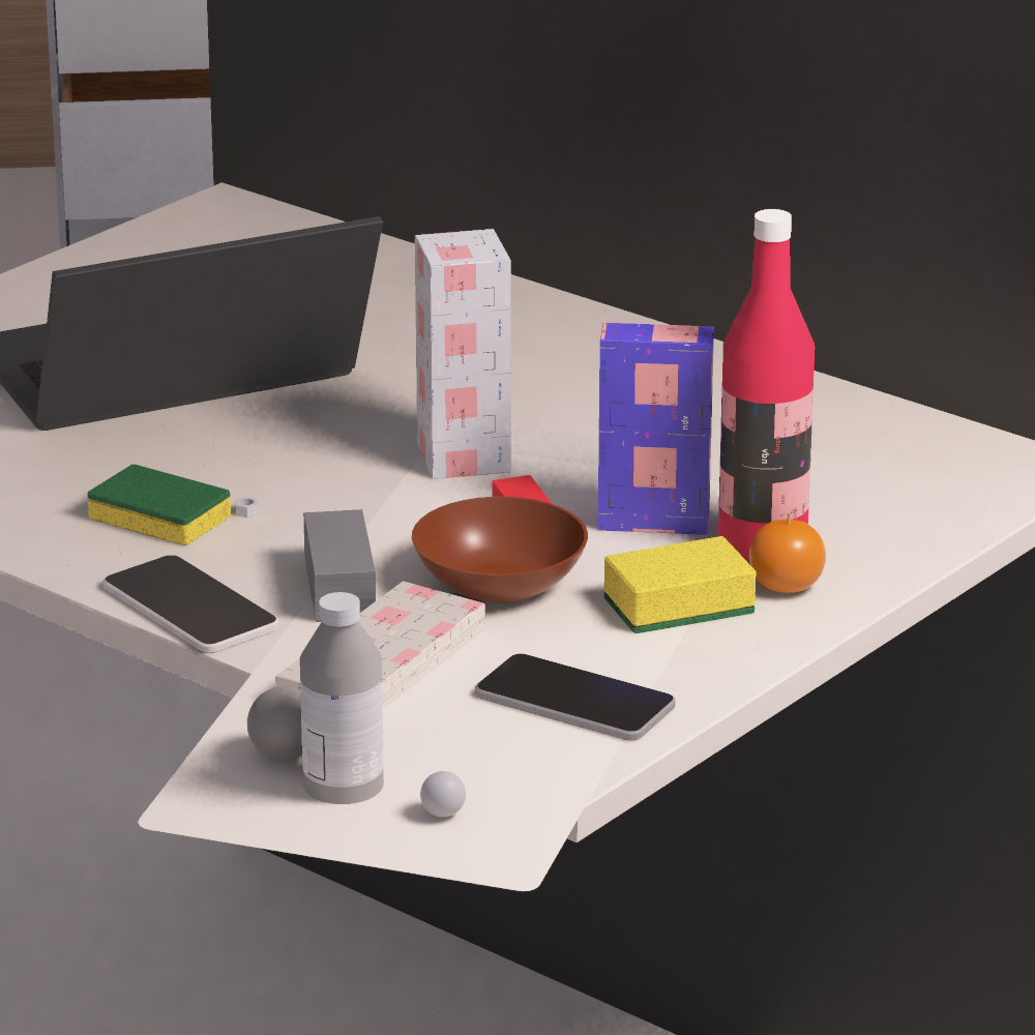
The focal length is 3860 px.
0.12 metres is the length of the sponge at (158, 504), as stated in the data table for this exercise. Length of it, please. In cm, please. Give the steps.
Real span ≈ 12.0 cm (given)
No estimate is needed, so the answer is 12.0 cm.
